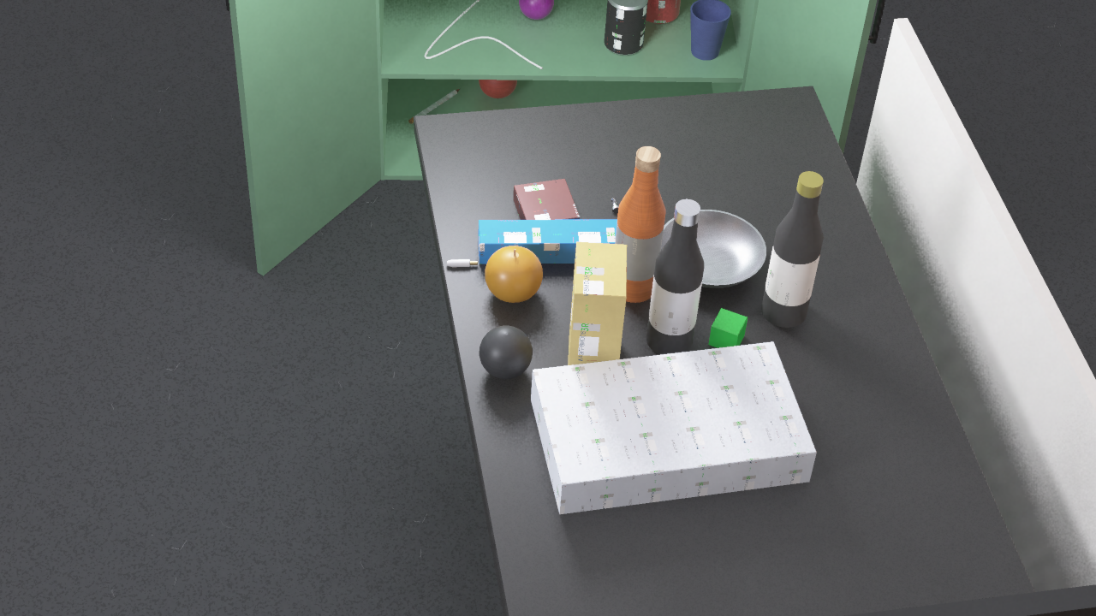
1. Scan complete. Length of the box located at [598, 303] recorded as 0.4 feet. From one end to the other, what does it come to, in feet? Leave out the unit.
0.4
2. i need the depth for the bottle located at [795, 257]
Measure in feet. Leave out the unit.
5.9
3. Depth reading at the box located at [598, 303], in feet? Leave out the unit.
5.6
